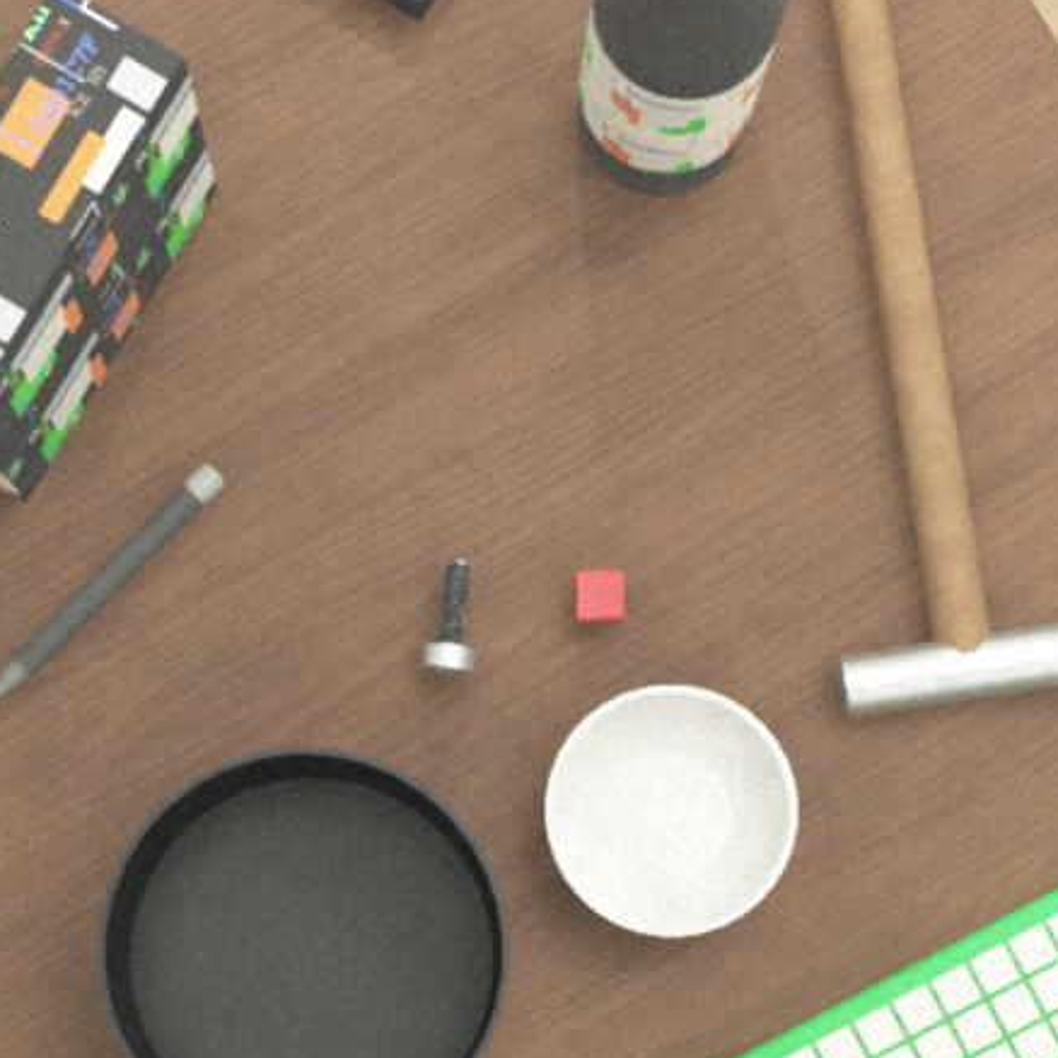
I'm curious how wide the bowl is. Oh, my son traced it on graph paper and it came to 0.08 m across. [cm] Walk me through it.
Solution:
Real span = 8.0 cm (from the question)
No estimate is needed, so the answer is 8.0 cm.
